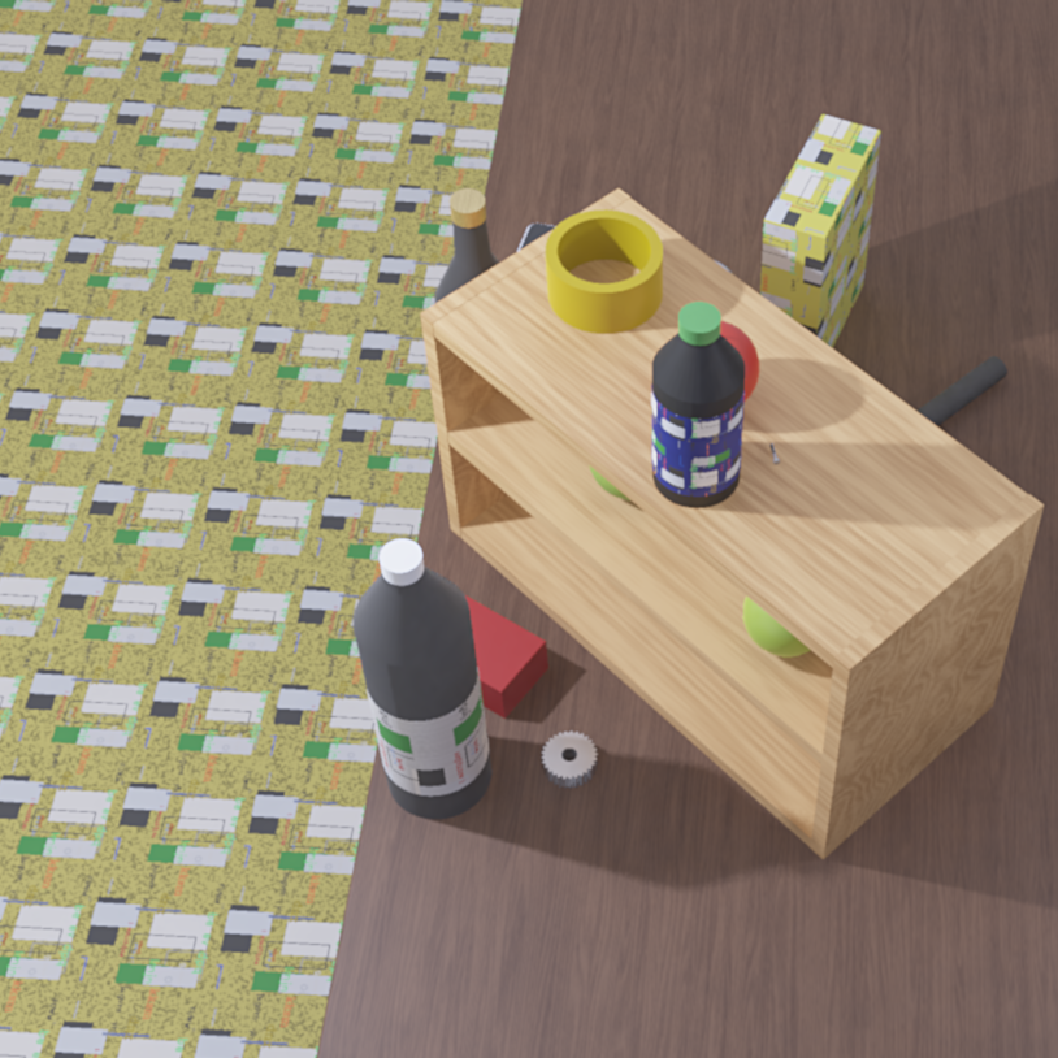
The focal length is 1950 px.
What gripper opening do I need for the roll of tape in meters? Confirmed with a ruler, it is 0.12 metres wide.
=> 0.12
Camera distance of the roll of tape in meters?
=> 2.11
